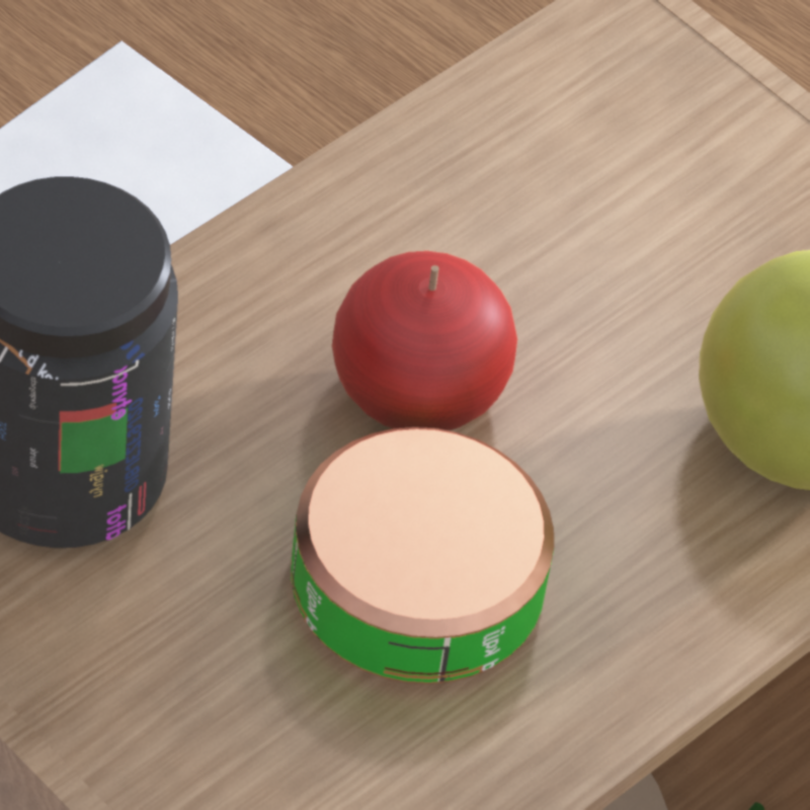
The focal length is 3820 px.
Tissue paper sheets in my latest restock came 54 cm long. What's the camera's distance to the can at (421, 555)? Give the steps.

Actual size ~ 8.3 cm
Endpoints: (294, 530), (547, 580)
Size in the image = sqrt((547 - 294)**2 + (580 - 530)**2) = 258 px
Depth = focal length * actual size / size in the image = 3820 * 8.3 / 258 = 122.9 cm
